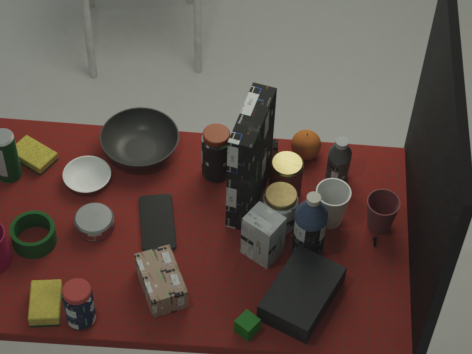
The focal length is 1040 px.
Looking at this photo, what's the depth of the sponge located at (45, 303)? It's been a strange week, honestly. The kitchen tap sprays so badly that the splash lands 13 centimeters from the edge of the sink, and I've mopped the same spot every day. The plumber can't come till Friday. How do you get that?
True span ≈ 9.9 cm
Edge pixels: (44, 326), (46, 280)
Span in the image = √((46 − 44)² + (326 − 280)²) = 46 px
Depth = focal length × true span ÷ span in the image = 1040 × 9.9 ÷ 46 = 223.8 cm
